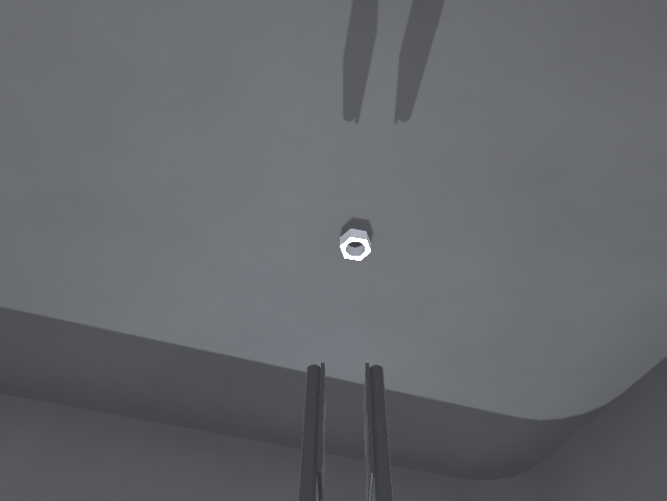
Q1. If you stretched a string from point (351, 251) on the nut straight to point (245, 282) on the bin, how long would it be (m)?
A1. 0.044 metres

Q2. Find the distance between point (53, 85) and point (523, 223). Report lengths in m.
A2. 0.151 metres

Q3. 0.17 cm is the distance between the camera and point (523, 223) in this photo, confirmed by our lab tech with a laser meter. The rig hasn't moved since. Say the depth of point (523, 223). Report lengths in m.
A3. About 0.166 metres, going by the photo. Is 0.17 cm a typo?

